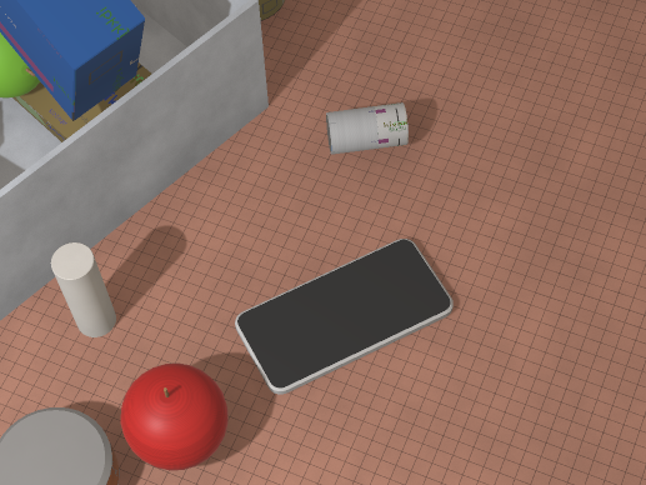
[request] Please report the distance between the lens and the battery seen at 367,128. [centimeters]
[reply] The battery seen at 367,128 sits about 90.7 cm away.
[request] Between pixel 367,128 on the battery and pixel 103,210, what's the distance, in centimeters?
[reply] I'd say 21.5 cm.
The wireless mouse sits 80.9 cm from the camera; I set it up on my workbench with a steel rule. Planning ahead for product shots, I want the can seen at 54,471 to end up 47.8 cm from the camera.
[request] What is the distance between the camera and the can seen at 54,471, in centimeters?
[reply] The can seen at 54,471 sits about 75.1 cm away.
